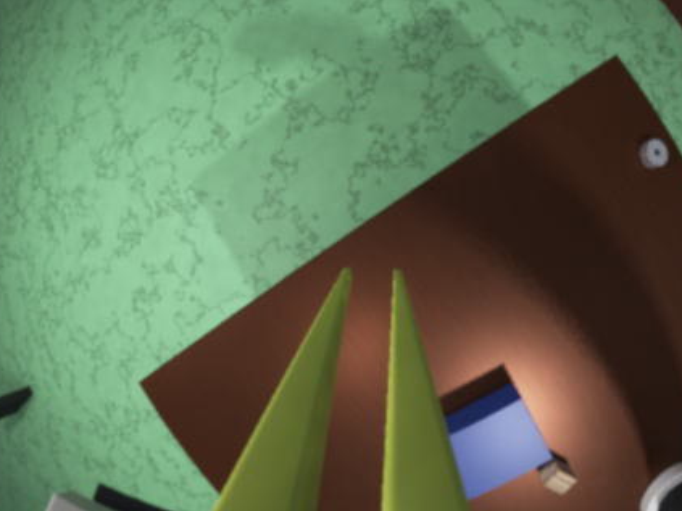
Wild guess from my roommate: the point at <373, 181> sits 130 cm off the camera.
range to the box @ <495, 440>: 28 cm
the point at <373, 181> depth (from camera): 100.1 cm
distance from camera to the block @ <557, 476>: 28 cm
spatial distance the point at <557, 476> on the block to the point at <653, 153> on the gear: 32.2 cm
